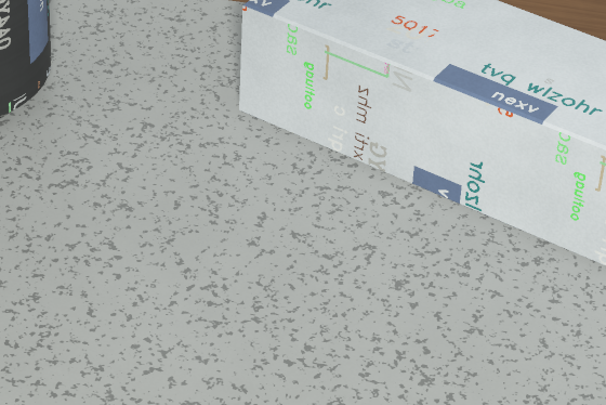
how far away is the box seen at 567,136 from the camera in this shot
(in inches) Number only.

21.8

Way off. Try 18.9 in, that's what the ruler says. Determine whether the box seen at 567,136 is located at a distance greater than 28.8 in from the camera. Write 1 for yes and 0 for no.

0

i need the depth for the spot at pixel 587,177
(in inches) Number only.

19

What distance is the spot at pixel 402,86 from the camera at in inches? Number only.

19.7

